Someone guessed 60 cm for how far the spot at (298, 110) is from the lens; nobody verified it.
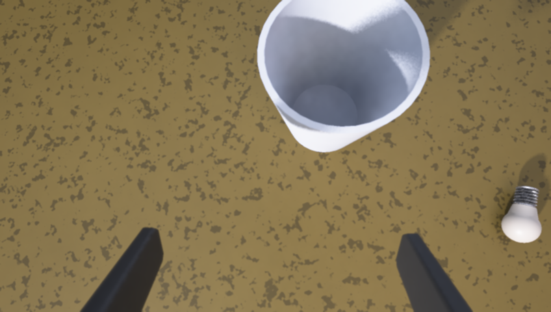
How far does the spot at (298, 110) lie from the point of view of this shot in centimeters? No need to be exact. 22
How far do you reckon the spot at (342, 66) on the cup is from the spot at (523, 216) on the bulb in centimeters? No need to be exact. 14
